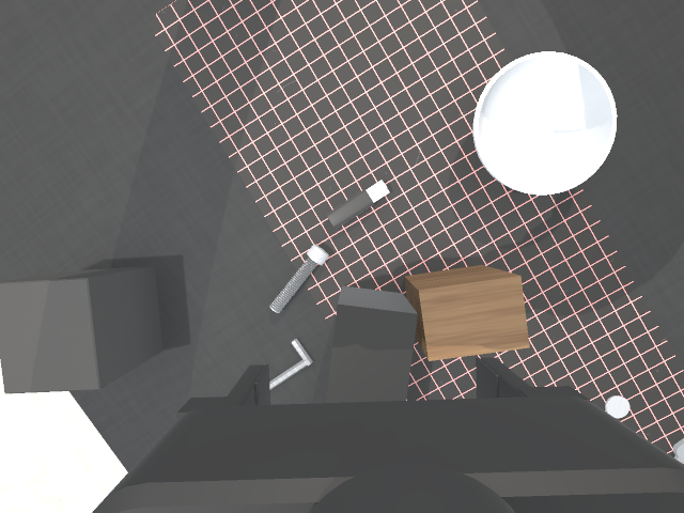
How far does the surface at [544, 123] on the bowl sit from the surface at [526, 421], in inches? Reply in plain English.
approx 10.2 inches
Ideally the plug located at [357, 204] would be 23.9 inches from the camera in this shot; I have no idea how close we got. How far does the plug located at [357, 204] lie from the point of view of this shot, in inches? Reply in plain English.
Approximately 11 inches.
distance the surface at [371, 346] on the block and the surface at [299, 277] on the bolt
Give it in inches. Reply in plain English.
3.5 inches or so.
